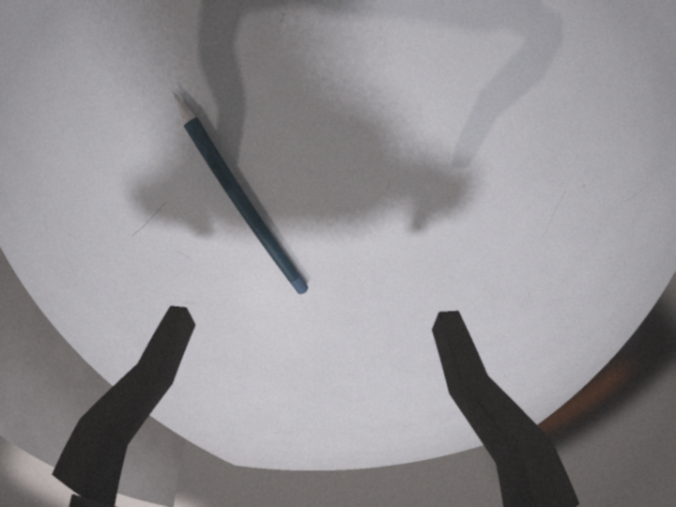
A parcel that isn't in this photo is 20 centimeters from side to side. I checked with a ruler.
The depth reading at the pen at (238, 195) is 11.6 centimeters.
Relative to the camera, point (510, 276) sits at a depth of 16.2 centimeters.
